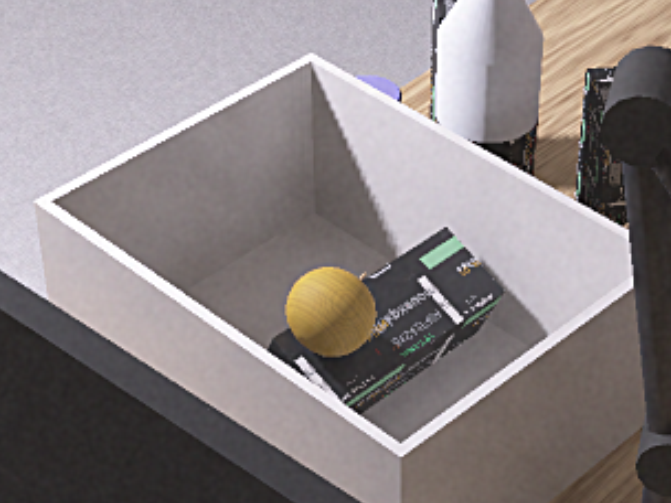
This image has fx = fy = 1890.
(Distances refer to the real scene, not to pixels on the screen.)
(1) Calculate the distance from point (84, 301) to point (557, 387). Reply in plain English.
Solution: It's about 0.39 meters.
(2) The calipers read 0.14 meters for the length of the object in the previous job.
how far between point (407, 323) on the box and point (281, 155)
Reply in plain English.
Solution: Just about 0.24 meters.
